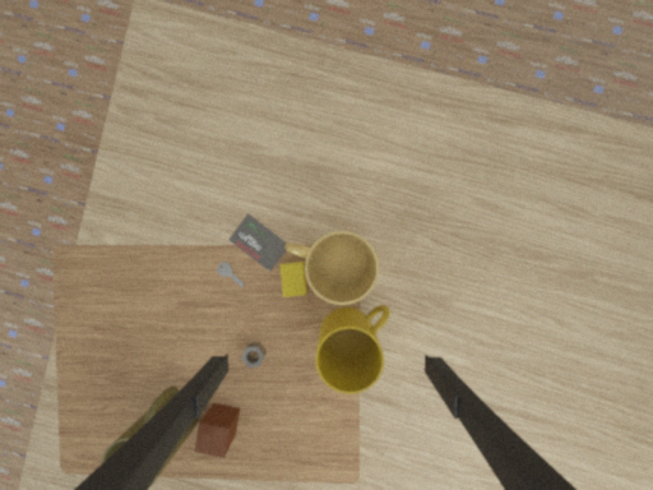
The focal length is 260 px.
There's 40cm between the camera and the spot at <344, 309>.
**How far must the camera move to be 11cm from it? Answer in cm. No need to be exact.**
29

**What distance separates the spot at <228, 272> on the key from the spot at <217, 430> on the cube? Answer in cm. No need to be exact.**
24

